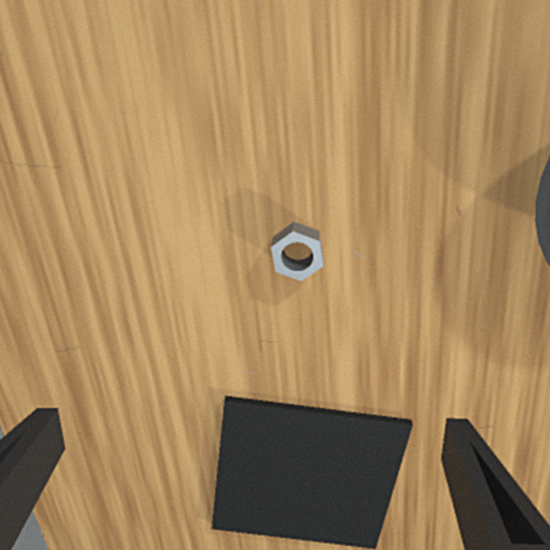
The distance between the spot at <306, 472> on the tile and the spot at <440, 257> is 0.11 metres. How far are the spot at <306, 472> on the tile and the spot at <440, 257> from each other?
Using the given value, 0.11 metres.
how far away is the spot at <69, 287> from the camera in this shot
The depth is 0.209 metres.
